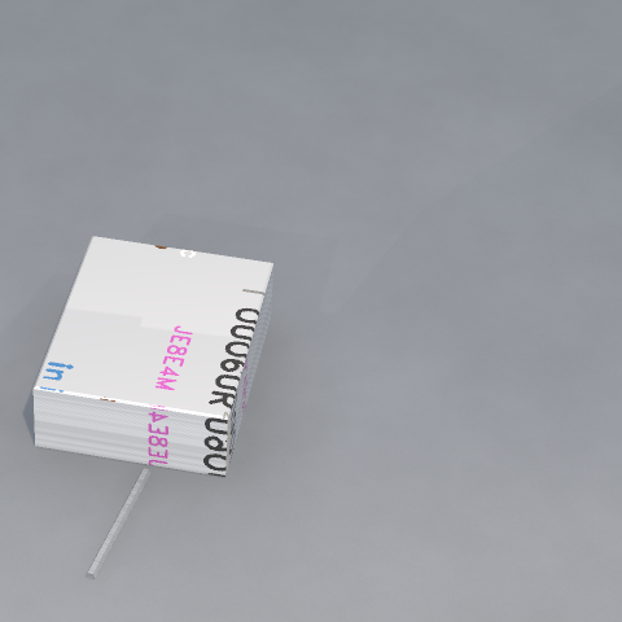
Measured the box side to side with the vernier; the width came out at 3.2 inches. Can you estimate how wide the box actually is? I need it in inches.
The answer is 3.2 inches.
